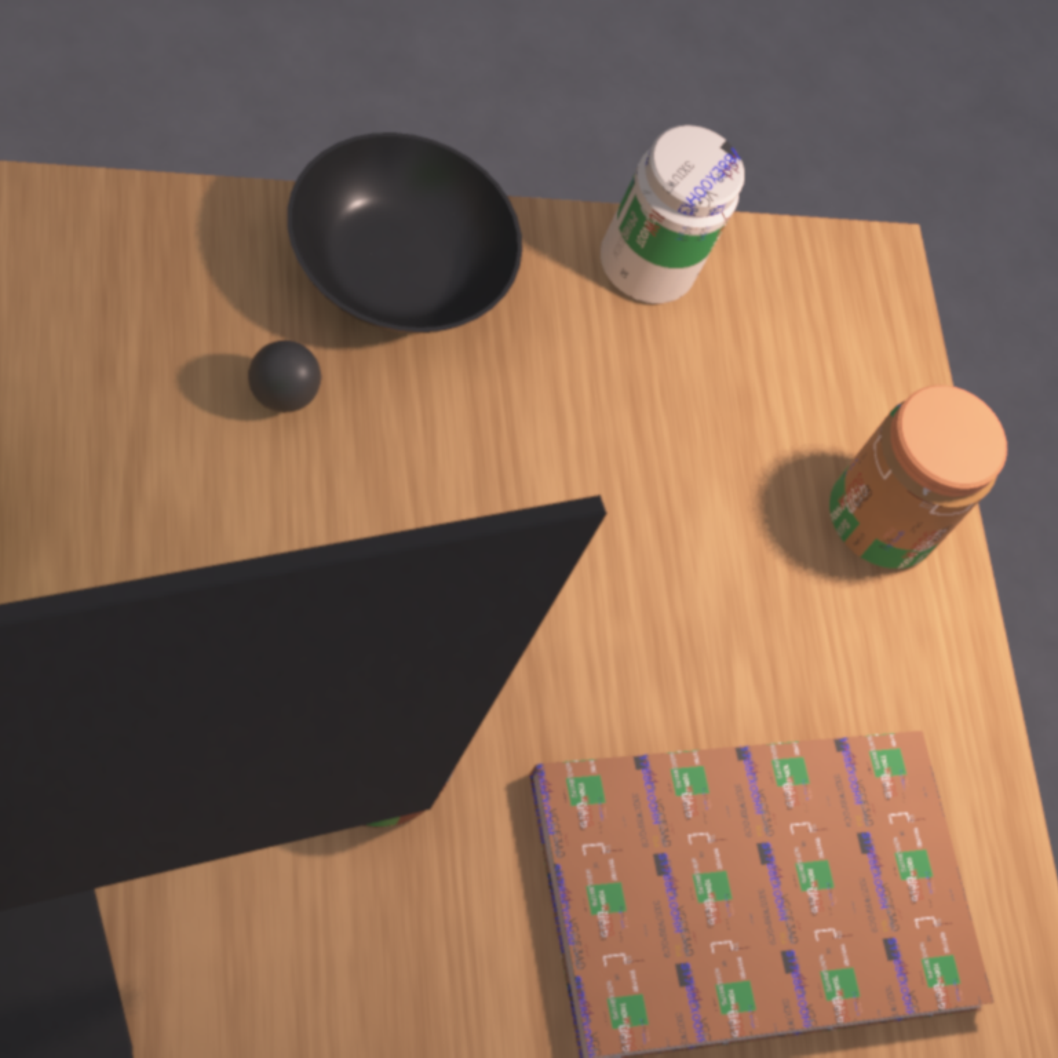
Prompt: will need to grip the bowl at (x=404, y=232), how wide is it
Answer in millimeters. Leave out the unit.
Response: 144

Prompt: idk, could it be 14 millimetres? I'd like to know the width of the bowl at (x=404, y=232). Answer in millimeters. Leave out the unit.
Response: 144

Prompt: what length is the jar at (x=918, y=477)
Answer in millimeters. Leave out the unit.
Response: 124

